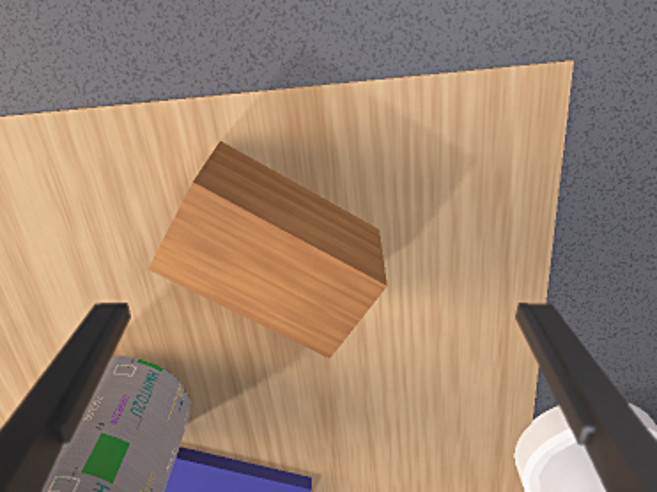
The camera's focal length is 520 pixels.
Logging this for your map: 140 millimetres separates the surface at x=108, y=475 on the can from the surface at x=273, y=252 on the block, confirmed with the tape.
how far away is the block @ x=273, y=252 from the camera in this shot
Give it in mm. 224 millimetres.
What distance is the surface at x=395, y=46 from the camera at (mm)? 235 millimetres.
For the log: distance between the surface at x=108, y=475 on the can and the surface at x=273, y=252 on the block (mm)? 140 millimetres.
